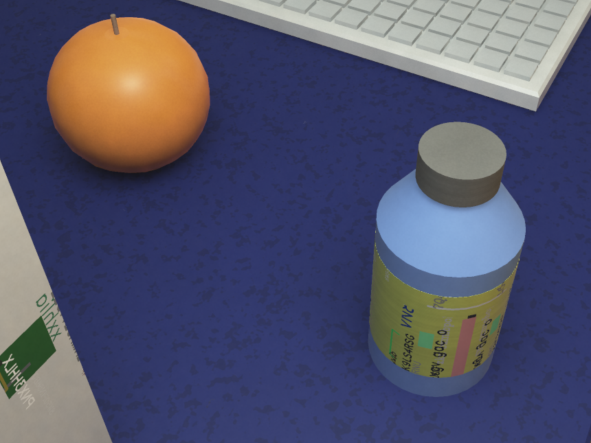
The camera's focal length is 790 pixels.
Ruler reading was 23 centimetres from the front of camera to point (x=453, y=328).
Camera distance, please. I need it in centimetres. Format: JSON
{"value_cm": 23}
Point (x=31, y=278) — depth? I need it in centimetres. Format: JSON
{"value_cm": 17.1}
